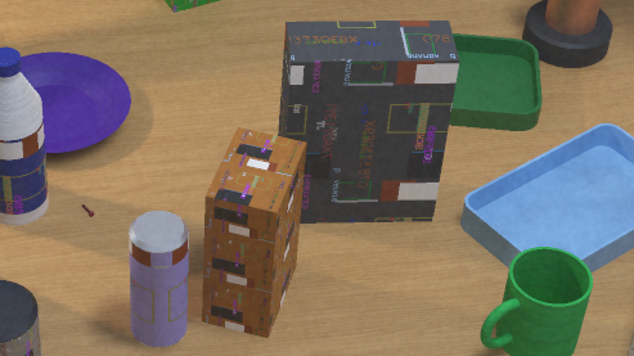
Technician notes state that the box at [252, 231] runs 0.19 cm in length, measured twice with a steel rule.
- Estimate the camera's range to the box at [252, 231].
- 1.35 meters
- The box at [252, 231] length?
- Roughly 0.19 meters. The 0.19 cm figure must have the wrong number or unit.
